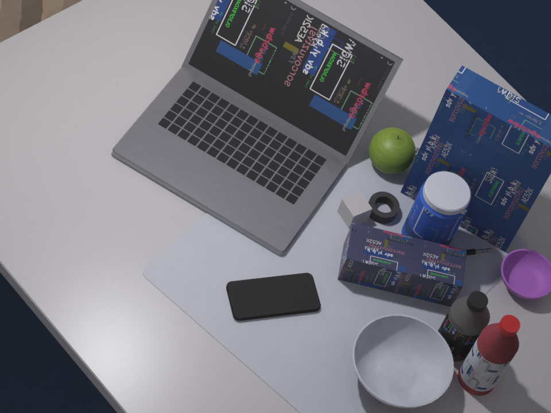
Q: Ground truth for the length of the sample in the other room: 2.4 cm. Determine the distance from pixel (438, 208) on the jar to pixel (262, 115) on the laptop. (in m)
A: 0.37 metres.
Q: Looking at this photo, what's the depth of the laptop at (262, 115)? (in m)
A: 2.71 metres.
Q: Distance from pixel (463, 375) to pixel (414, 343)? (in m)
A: 0.09 metres.
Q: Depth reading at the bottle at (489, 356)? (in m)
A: 2.41 metres.
